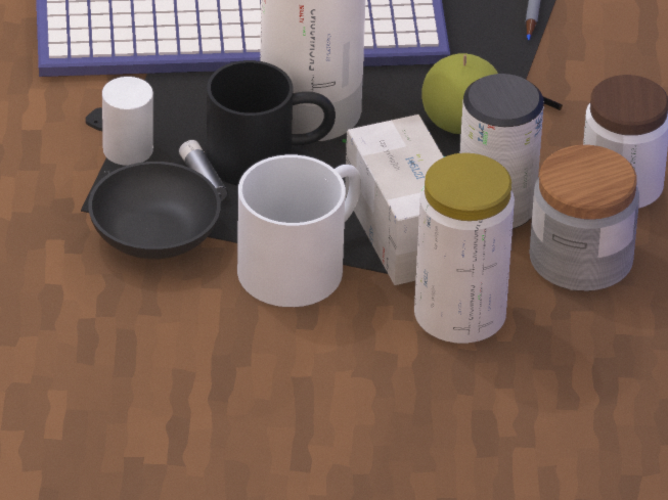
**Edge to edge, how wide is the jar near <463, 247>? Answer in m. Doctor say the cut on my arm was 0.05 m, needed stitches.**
0.07

